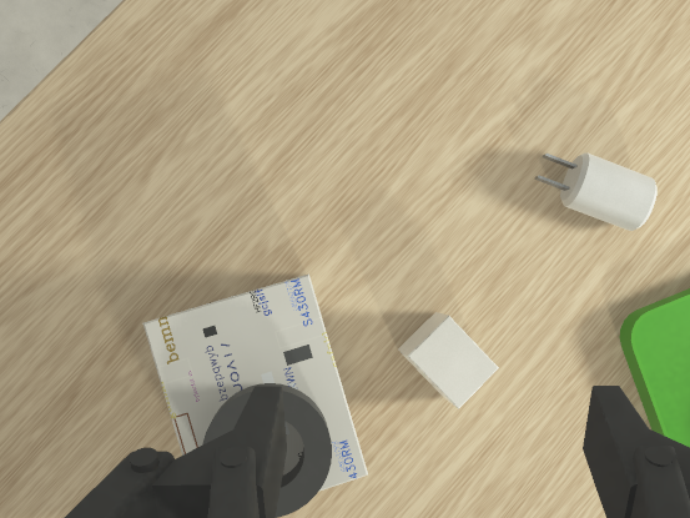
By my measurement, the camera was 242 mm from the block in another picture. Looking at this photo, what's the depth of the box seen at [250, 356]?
349 mm, roughly.
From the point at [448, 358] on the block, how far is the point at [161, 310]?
Around 151 mm, point to point.
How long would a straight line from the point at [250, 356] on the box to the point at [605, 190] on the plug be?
The distance is about 202 mm.
